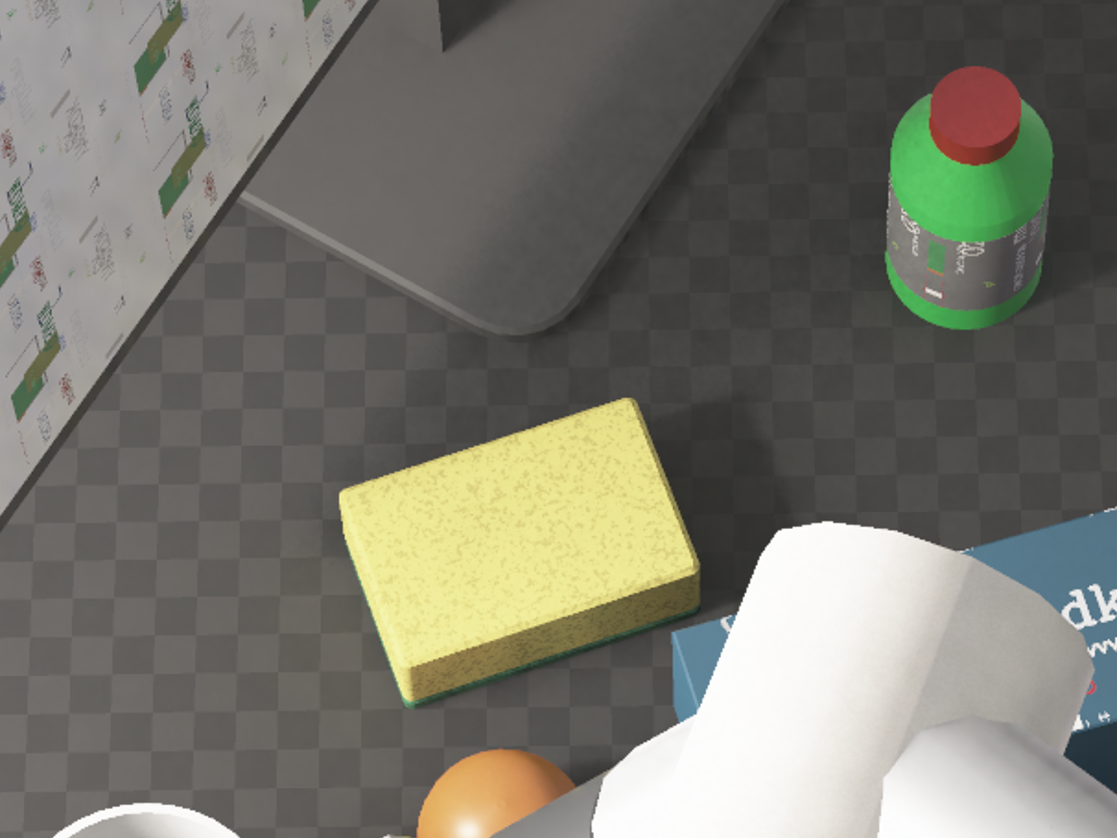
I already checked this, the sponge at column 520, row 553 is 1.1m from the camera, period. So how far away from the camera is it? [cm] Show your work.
Depth = 110.0 cm (as stated)
There's nothing to calculate: the depth is 110.0 cm.
